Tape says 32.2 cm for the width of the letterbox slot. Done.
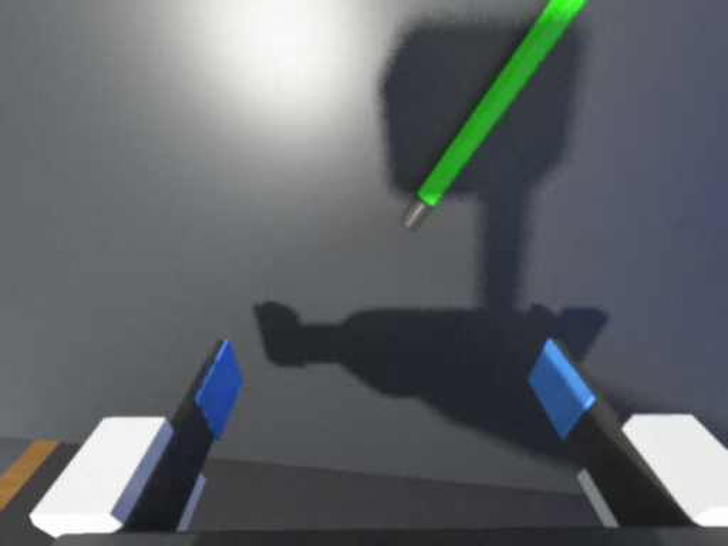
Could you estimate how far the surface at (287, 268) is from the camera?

11.5 cm

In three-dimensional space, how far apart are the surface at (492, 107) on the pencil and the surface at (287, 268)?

8.6 cm

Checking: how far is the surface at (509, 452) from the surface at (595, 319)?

12 cm

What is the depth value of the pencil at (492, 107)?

7.8 cm

